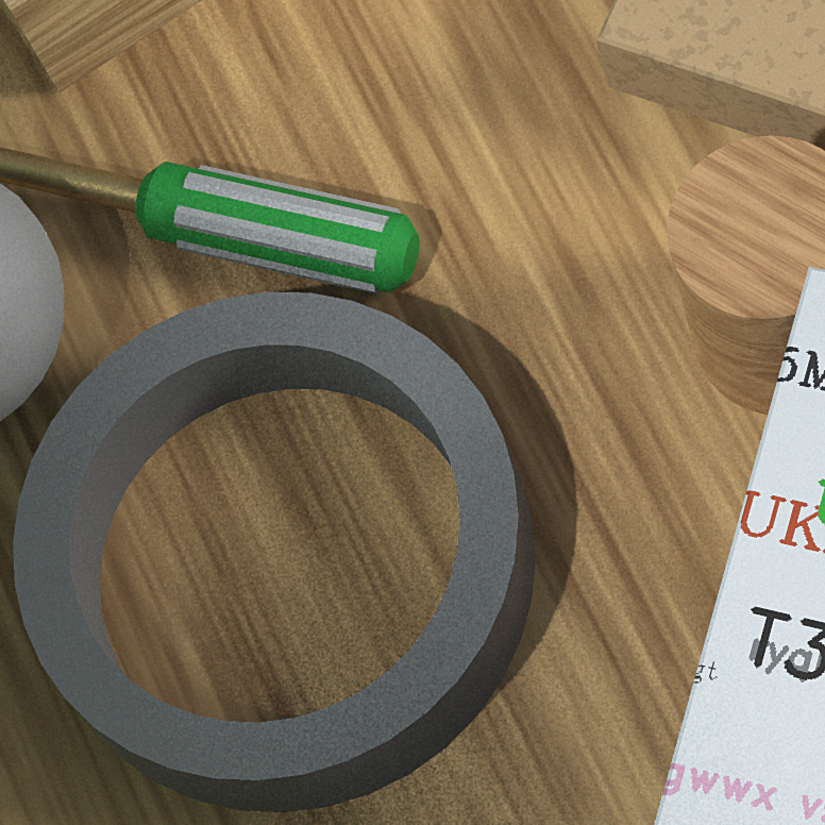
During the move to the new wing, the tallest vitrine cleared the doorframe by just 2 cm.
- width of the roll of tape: 9.7 cm.
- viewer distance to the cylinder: 65.7 cm.
